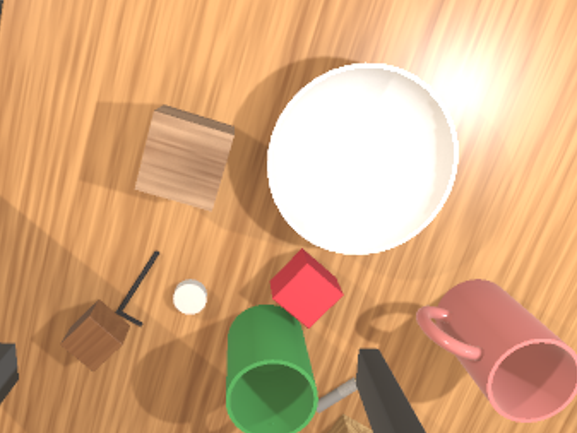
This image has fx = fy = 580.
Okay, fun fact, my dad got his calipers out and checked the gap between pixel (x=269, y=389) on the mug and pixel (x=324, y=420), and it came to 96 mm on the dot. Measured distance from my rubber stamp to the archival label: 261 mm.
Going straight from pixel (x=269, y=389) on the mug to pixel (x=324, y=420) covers 96 mm.
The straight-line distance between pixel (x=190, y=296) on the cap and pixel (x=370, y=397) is 417 mm.
